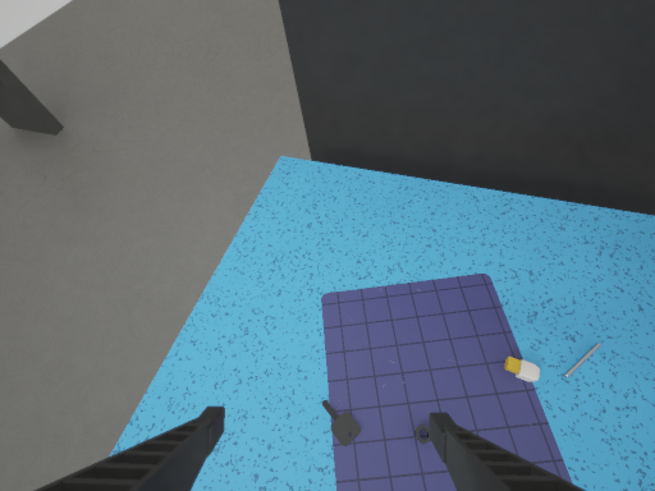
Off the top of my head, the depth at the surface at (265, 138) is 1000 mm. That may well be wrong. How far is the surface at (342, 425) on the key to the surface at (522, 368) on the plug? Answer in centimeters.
21.2 centimetres
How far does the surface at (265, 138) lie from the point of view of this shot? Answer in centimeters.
210.3 centimetres
